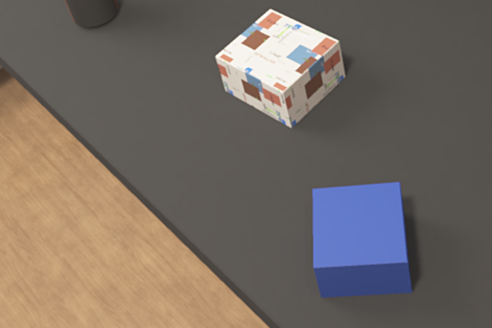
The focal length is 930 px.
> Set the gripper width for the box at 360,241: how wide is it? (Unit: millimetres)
It's about 79 millimeters across.
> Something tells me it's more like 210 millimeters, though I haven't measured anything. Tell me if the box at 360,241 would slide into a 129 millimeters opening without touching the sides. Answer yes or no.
yes
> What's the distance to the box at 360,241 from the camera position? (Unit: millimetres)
It's roughly 796 millimeters from the lens.
